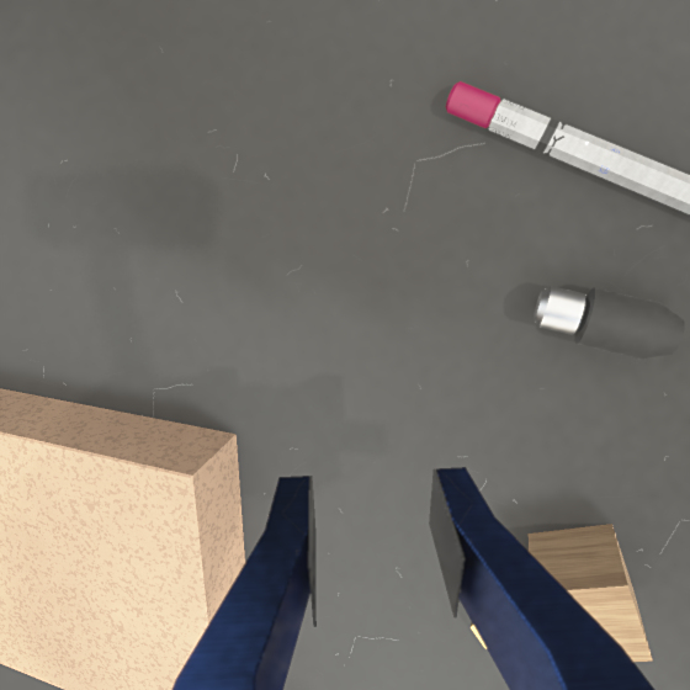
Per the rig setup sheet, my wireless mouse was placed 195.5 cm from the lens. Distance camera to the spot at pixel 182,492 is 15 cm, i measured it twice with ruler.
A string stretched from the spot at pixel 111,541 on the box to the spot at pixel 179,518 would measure 3.4 cm.
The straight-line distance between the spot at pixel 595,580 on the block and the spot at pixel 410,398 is 6.4 cm.
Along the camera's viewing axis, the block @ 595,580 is 12.3 cm out.
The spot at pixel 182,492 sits 15 cm from the camera.
